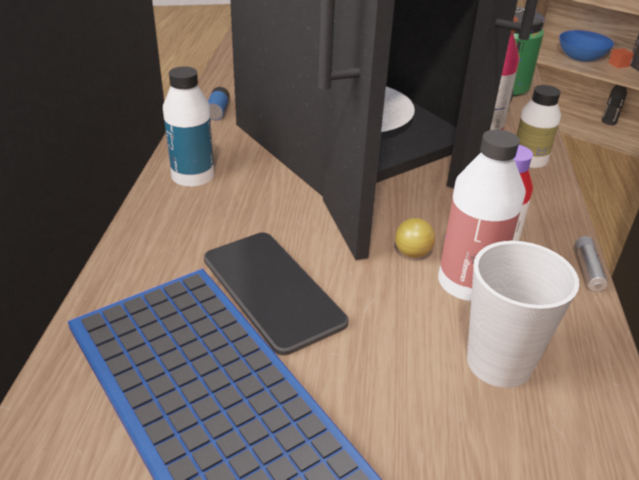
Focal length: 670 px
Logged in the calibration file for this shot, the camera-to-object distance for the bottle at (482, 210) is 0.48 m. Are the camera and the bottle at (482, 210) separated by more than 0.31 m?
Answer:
Yes
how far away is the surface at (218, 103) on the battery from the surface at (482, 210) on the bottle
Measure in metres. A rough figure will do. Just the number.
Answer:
0.37
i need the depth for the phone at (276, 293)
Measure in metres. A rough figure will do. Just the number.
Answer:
0.52
